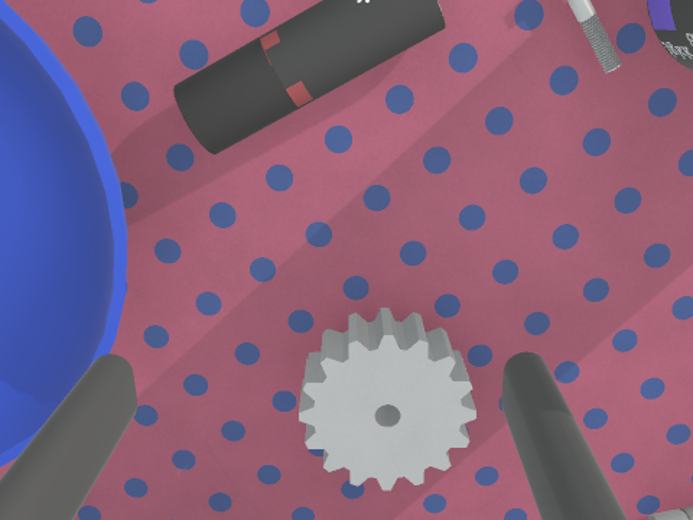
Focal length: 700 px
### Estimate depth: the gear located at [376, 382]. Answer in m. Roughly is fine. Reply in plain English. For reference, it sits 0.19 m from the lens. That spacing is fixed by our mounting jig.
The camera is 0.19 m from the gear located at [376, 382].

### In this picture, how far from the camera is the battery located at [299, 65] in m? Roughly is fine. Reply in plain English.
The depth is 0.16 m.

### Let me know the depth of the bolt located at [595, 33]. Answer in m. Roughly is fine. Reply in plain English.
The depth is 0.17 m.

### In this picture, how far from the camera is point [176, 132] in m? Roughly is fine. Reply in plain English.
It's 0.19 m away.

